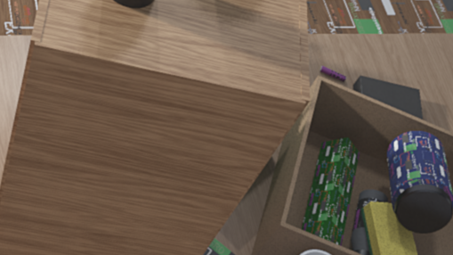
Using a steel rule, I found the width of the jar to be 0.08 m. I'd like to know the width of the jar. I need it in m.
0.08 meters
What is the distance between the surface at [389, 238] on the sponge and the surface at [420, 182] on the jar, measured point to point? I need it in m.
0.094 meters
